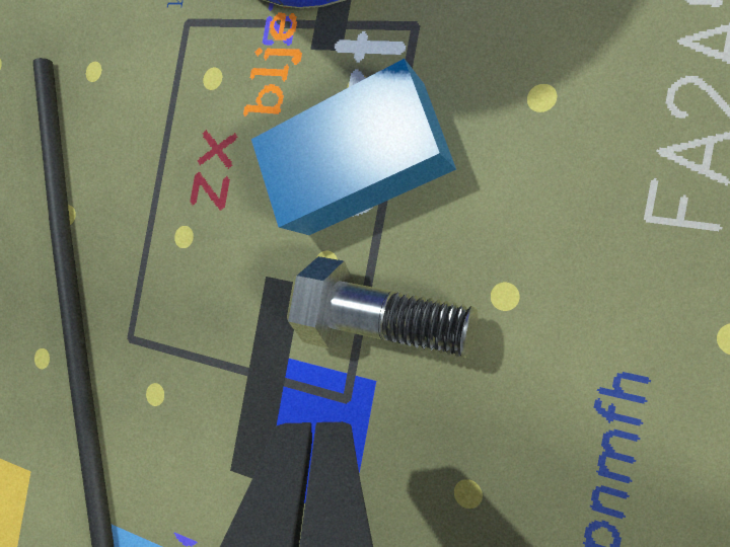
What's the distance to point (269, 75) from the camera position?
16.7 cm
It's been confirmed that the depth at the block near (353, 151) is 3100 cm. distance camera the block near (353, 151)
That 3100 cm doesn't fit this picture. I'd estimate 13.8 cm.
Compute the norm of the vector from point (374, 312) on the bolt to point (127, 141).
10.4 cm
